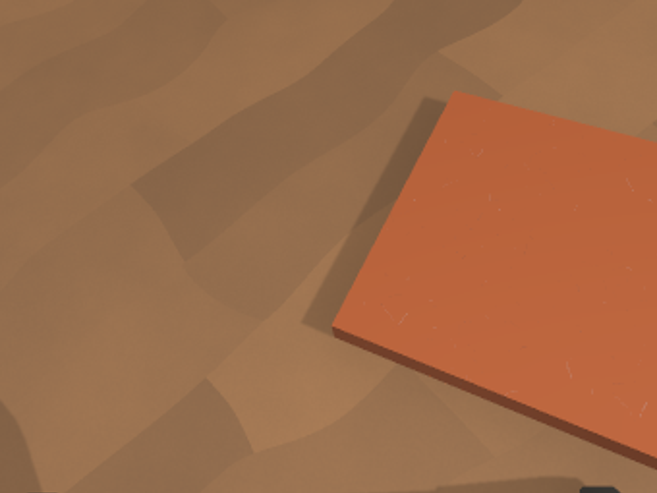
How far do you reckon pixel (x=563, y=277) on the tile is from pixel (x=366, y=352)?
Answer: 2 inches
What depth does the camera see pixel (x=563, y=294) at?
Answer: 6.2 inches
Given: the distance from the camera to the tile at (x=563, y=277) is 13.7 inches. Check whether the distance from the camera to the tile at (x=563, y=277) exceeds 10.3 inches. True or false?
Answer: true
